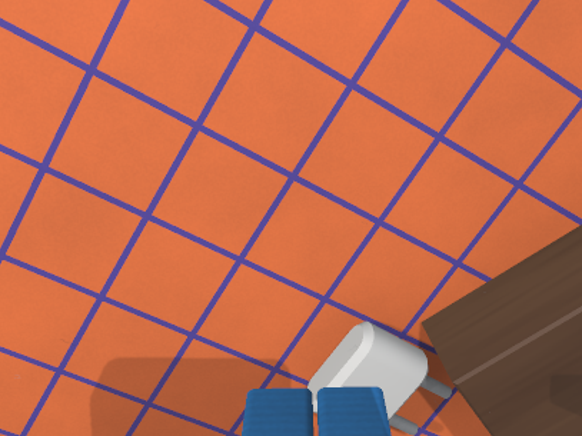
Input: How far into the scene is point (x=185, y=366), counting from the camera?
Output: 21.6 centimetres
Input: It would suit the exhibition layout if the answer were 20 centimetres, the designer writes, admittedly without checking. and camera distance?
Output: 21.6 centimetres
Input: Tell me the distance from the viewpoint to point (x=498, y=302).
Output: 20.5 centimetres
